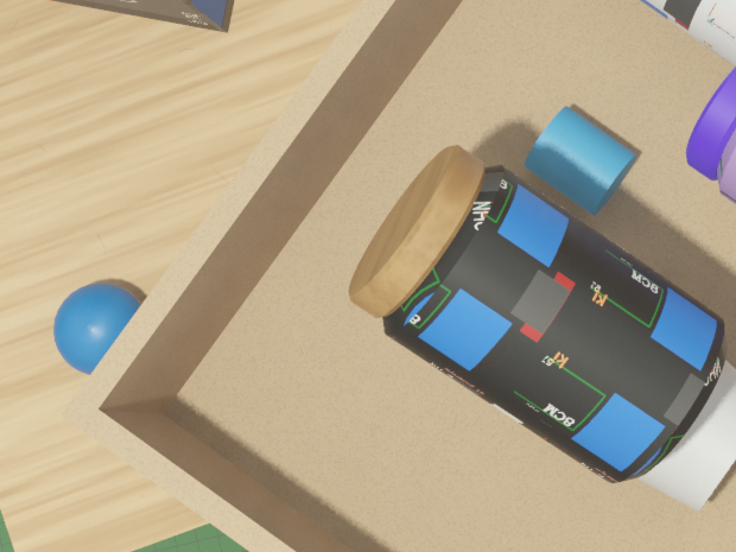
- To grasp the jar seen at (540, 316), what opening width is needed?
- Just about 7.7 centimeters.
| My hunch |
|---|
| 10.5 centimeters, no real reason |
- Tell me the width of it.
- I'd put it at 7.7 centimeters.
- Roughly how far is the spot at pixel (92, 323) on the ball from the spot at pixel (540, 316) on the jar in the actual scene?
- Estimated: 23.7 centimeters.
